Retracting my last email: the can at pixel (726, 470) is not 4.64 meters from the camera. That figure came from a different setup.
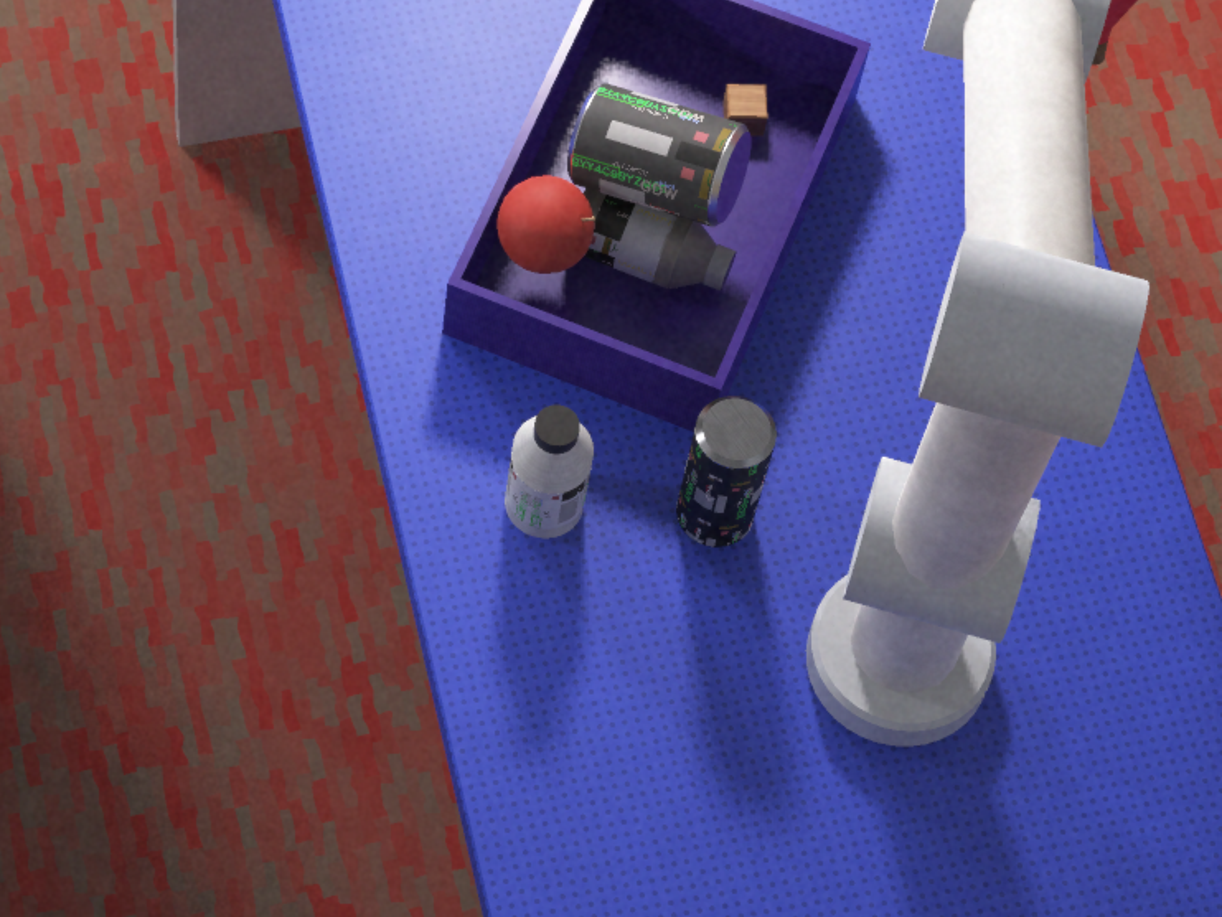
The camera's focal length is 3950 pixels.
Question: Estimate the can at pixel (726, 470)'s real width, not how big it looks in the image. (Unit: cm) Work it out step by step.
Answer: Depth ≈ 260.4 cm
Opposite edges: (688, 462), (765, 481)
Size in pixels = √((765 − 688)² + (481 − 462)²) = 79 px
True size = depth × size in pixels ÷ focal length = 260.4 × 79 ÷ 3950 = 5.2 cm
